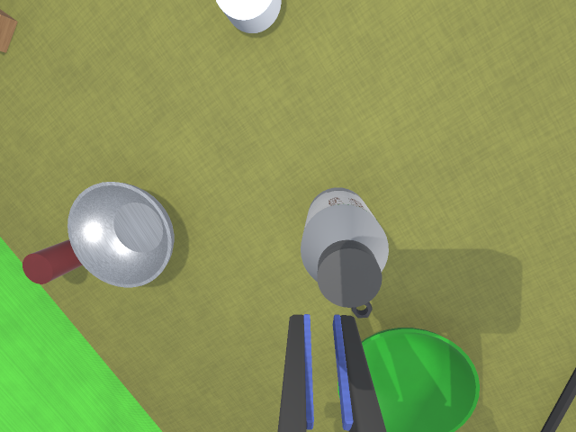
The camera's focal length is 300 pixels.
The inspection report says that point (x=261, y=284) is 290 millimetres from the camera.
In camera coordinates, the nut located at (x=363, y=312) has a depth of 280 millimetres.
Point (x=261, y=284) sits 290 millimetres from the camera.
